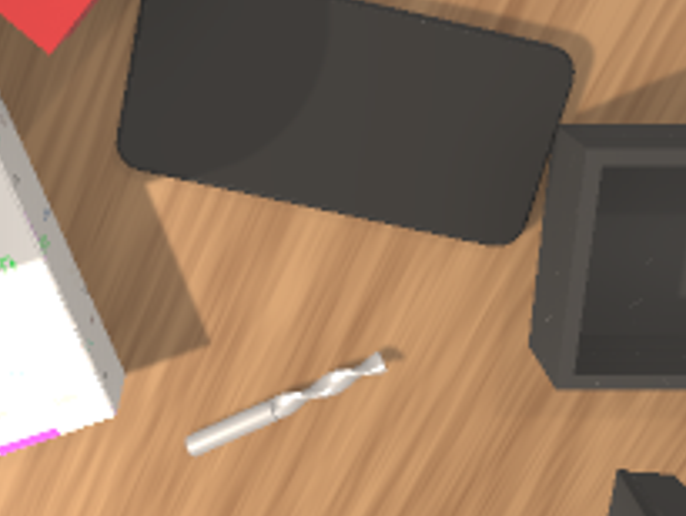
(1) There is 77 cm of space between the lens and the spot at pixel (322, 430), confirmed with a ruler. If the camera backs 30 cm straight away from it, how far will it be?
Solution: 107 cm
